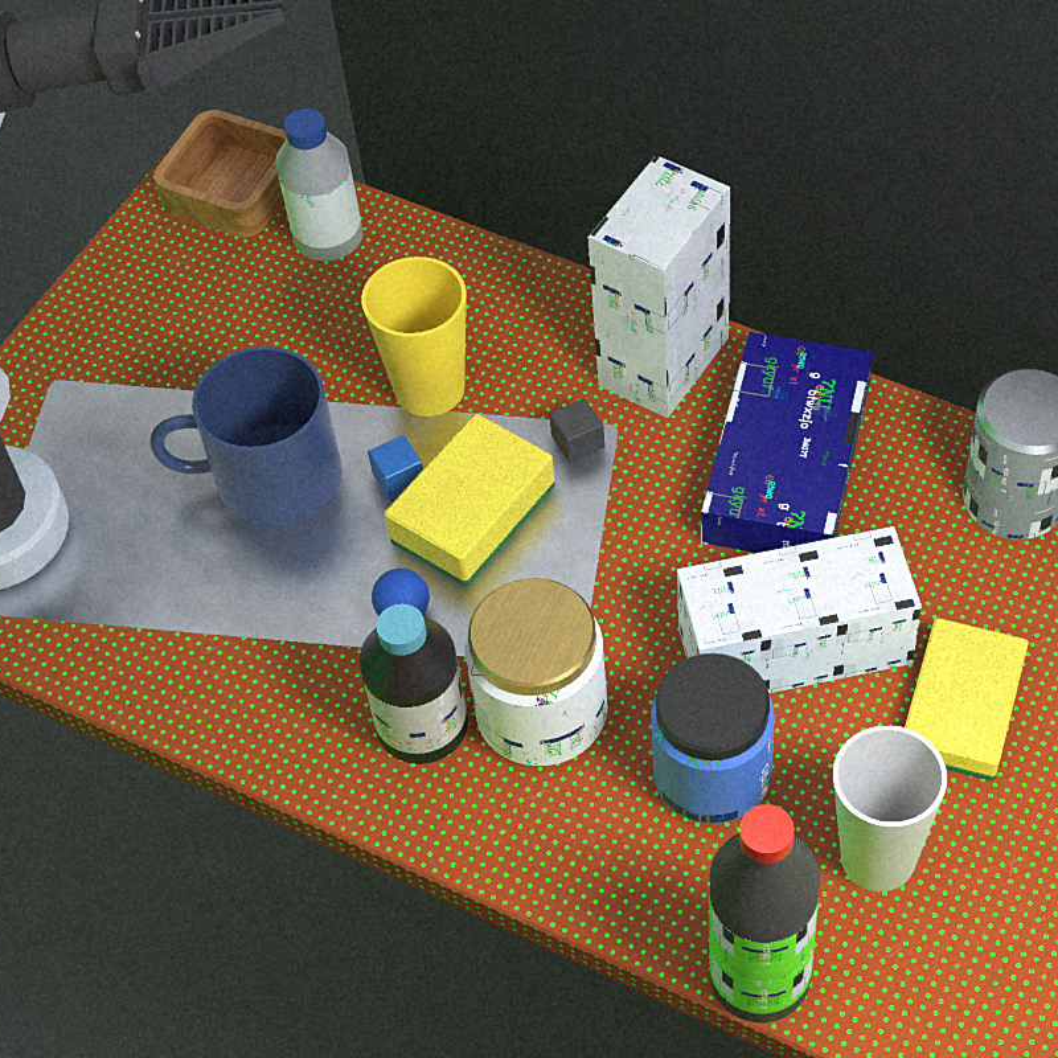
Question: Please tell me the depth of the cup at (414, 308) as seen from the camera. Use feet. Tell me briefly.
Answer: Maybe 5.3 feet.

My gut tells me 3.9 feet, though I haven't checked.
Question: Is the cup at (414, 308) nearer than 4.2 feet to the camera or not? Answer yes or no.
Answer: No

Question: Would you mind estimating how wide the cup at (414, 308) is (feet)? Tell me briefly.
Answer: 0.2 feet

